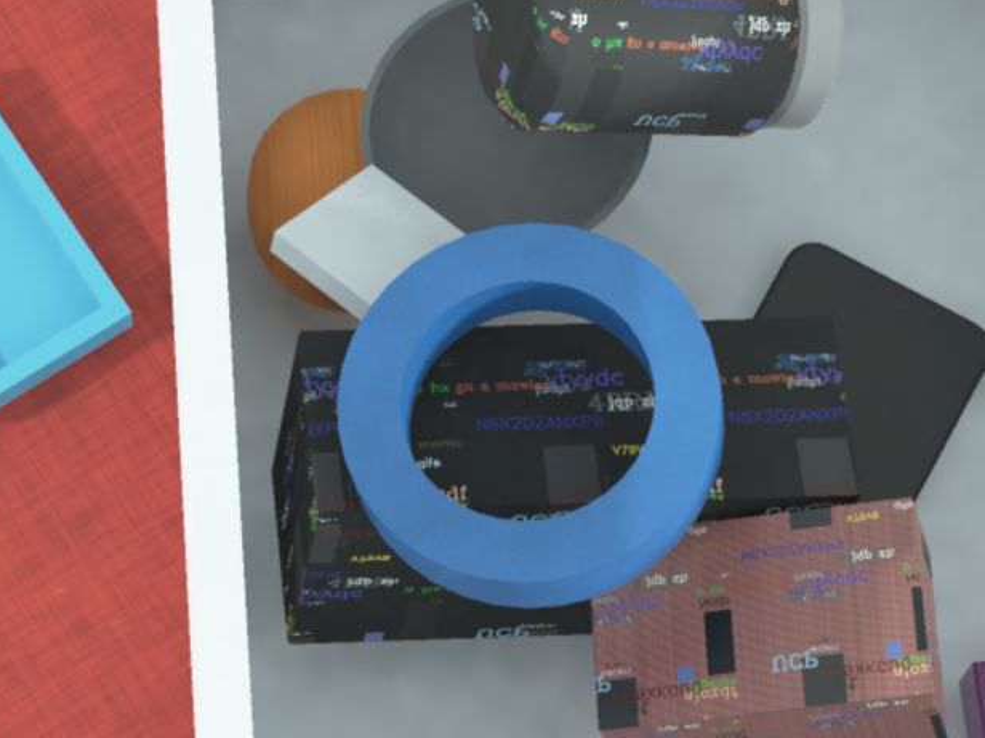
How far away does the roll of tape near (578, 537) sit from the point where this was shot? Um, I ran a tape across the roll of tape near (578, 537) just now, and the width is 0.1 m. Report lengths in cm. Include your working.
True size = 10.0 cm (from the question)
Opposite edges: (344, 459), (716, 372)
Size in the image = sqrt((716 - 344)^2 + (459 - 372)^2) = 382 px
Focal length ≈ 4710 px
Depth = focal length * true size / size in the image = 4710 * 10.0 / 382 = 123.3 cm
